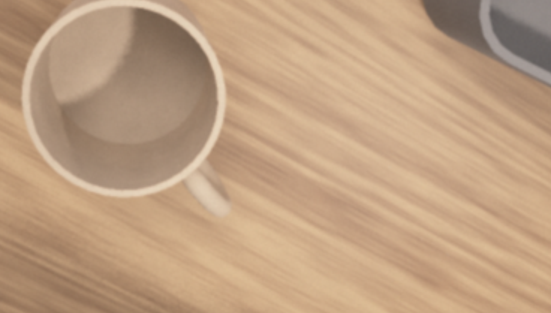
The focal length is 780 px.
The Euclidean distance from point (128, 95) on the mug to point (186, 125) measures 3 cm.
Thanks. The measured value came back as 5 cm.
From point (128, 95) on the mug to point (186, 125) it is 5 cm.
